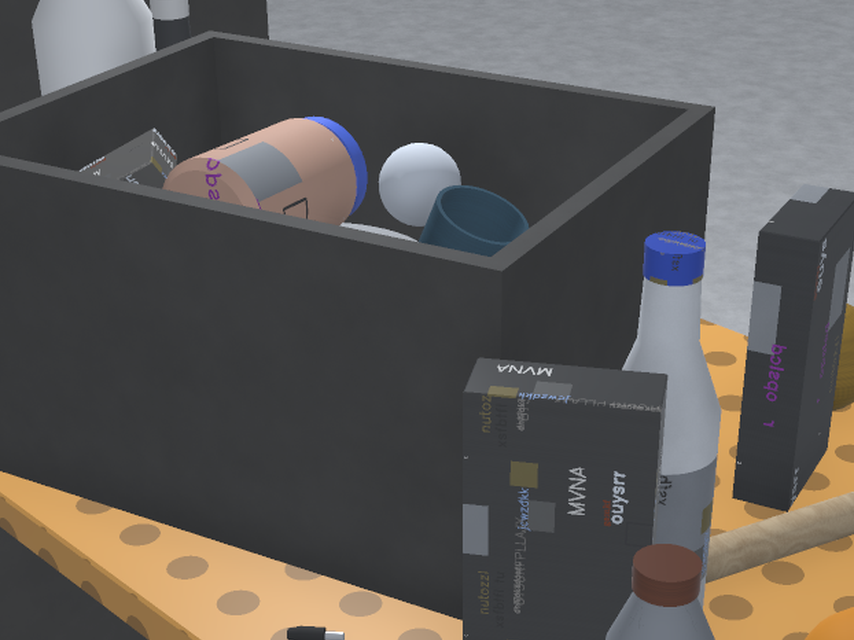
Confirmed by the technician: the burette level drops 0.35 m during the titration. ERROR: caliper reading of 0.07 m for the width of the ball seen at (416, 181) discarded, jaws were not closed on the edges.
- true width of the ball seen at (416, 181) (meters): 0.05
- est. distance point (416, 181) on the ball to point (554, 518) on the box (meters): 0.35
